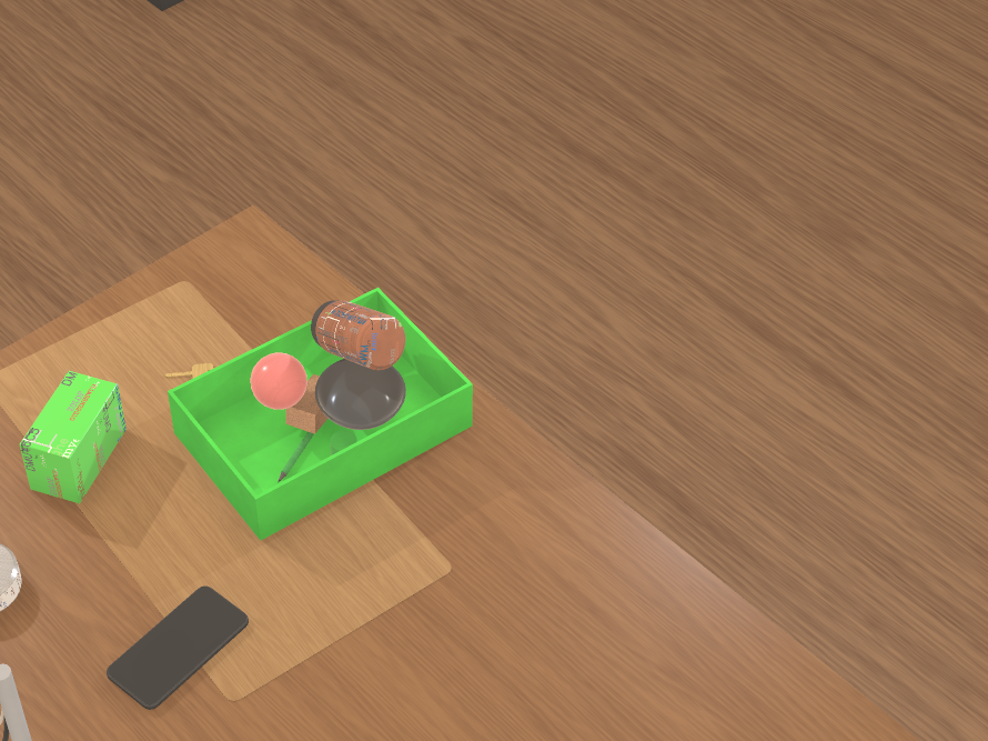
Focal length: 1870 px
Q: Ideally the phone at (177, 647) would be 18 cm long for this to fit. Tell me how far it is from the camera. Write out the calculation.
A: True span ~ 15.3 cm
Edges: (126, 693), (228, 600)
Span in pixels = sqrt((228 - 126)**2 + (693 - 600)**2) = 138 px
Depth = focal length * true span / span in pixels = 1870 * 15.3 / 138 = 207.3 cm
